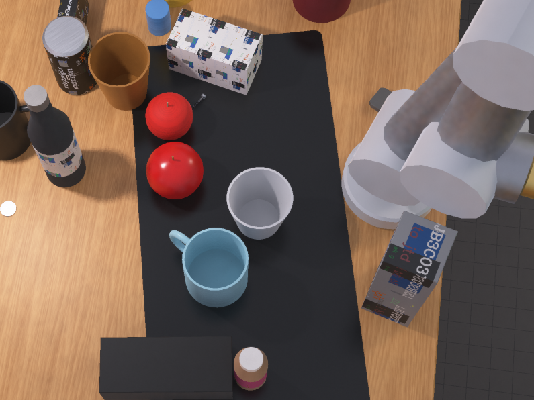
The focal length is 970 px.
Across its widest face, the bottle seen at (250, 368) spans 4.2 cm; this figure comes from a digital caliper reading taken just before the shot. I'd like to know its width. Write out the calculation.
Real size = 4.2 cm (from the question)
There's nothing to calculate: the width is 4.2 cm.
